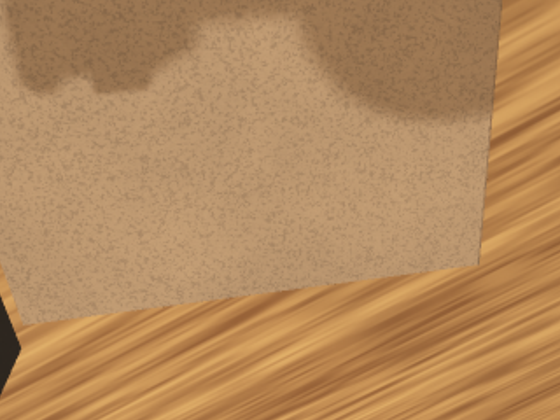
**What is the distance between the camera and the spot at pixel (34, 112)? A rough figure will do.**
0.16 m.

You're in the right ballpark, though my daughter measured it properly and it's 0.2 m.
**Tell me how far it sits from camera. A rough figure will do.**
0.2 m.

